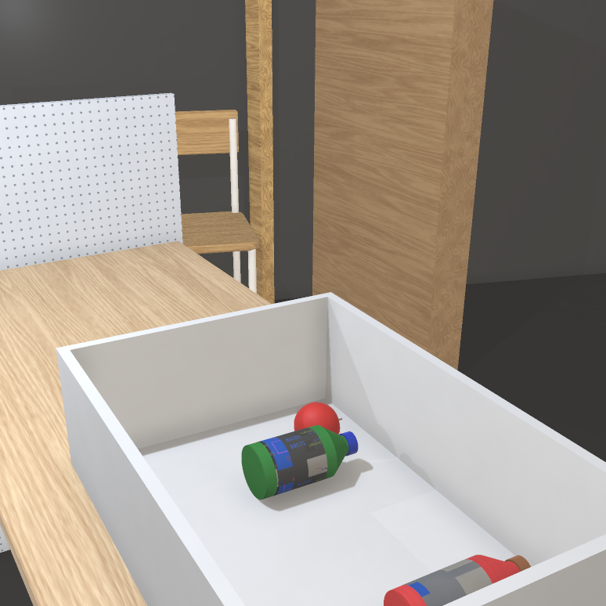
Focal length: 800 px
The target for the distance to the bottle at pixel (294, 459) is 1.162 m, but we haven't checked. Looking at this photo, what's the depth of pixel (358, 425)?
1.147 m
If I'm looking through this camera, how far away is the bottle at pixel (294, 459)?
0.966 m
